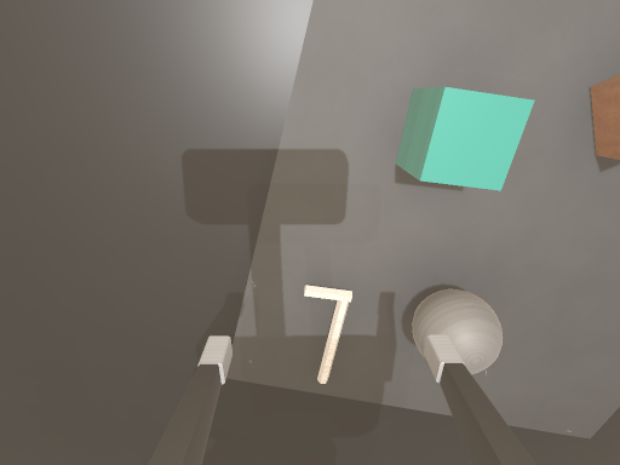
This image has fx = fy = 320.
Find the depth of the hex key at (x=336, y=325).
0.227m.
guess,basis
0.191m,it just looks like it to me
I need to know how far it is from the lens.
0.227m.
